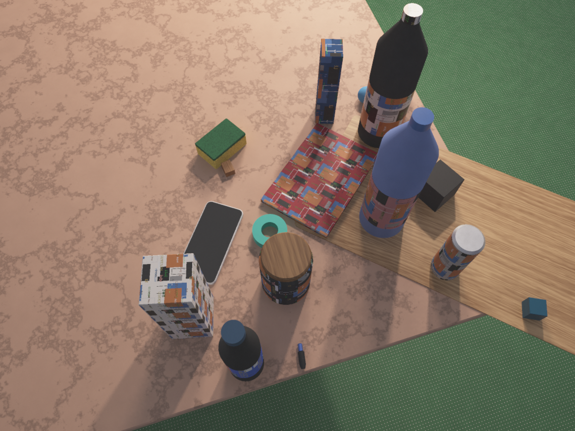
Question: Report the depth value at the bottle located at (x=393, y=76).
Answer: 81 centimeters.

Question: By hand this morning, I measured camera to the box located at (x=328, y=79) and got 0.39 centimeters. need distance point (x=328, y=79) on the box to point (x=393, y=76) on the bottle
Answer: 14.2 centimeters.

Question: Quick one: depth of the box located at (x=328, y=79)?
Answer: That 0.39 centimeters doesn't fit this picture. I'd estimate 90.6 centimeters.

